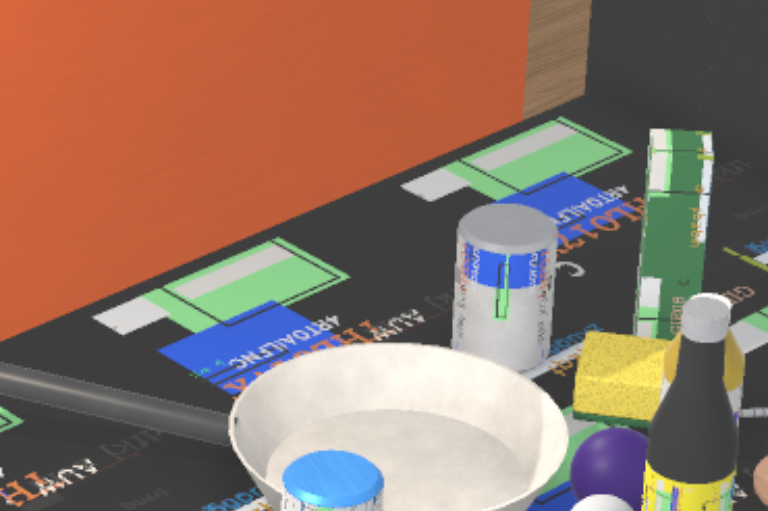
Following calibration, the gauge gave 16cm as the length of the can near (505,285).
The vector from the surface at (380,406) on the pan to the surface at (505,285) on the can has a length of 17cm.
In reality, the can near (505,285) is 10cm wide.
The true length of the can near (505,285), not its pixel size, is 16cm.
